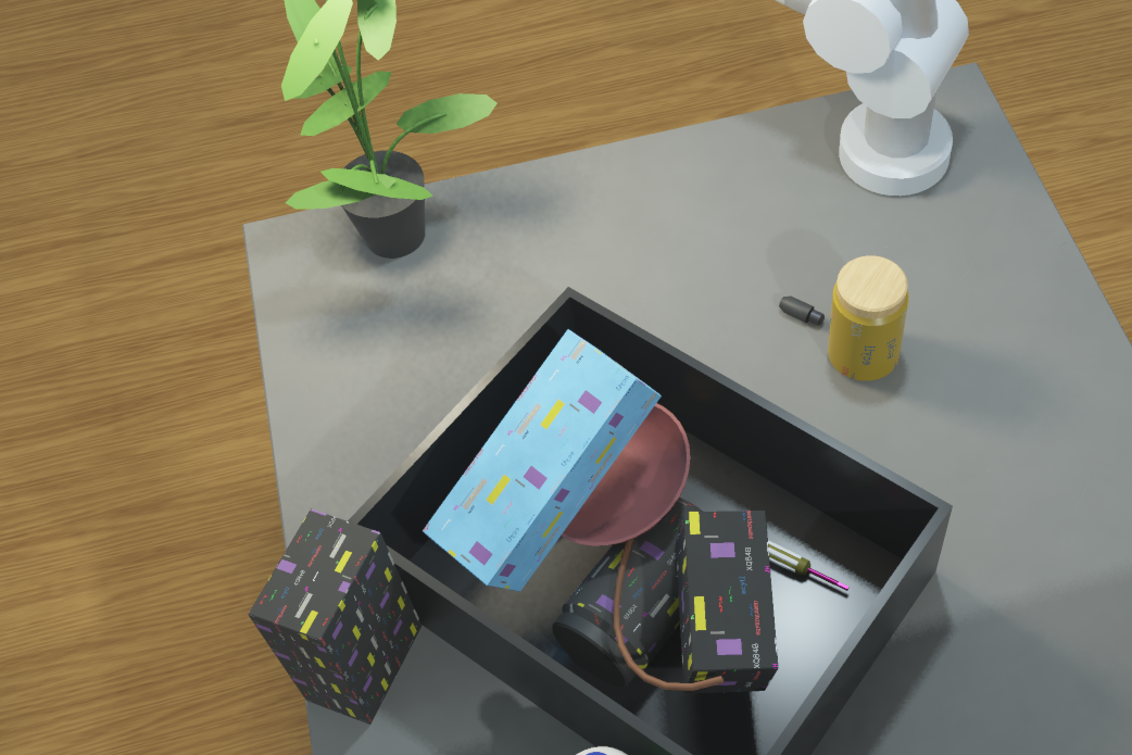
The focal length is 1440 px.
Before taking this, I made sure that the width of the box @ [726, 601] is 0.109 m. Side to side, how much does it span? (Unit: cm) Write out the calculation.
Real size = 10.9 cm (your figure)
Answer: 10.9 cm
